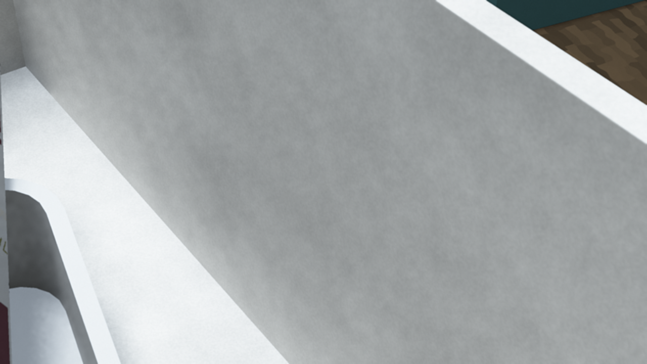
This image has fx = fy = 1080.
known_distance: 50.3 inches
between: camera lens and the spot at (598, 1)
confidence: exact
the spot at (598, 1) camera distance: 50.3 inches.
